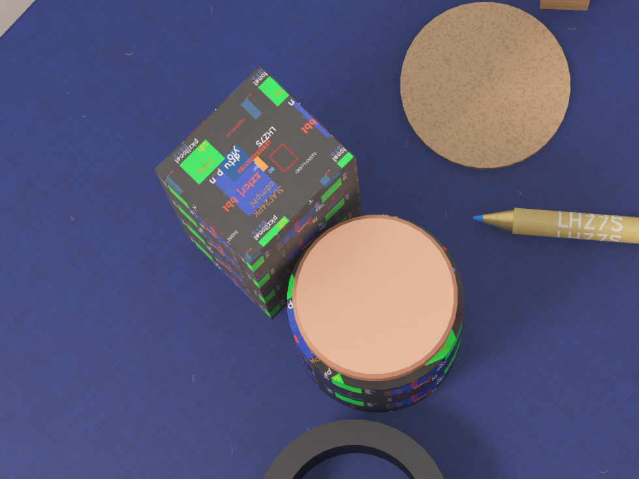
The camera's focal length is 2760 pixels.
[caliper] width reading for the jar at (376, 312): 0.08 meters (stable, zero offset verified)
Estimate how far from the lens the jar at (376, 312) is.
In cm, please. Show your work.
True size ≈ 8.0 cm (from the question)
Endpoints: (288, 313), (463, 313)
Apparent size = 463 − 288 = 175 px
Distance from the camera = focal length × true size / apparent size = 2760 × 8.0 / 175 = 126.2 cm
